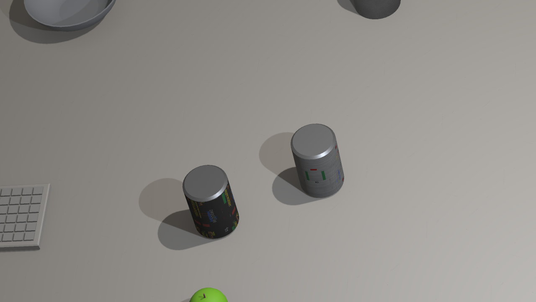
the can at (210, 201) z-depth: 267 centimeters.
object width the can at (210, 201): 7 centimeters.
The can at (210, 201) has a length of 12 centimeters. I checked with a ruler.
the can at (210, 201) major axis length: 12 centimeters.
